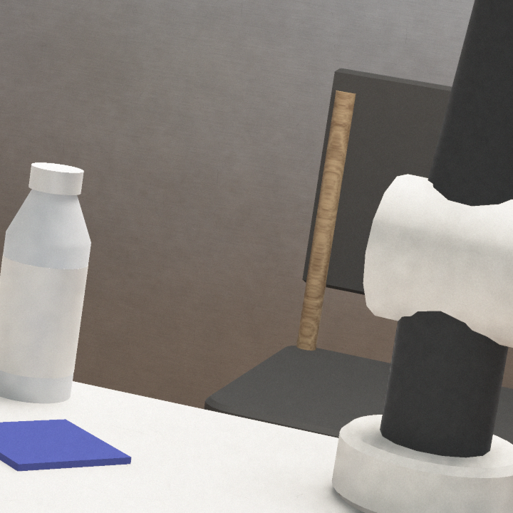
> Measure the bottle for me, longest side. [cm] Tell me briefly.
About 13.7cm.
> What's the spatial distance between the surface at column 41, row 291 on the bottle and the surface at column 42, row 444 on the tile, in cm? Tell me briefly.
Straight line: 11.3cm.
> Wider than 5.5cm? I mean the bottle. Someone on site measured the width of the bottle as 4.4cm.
No.
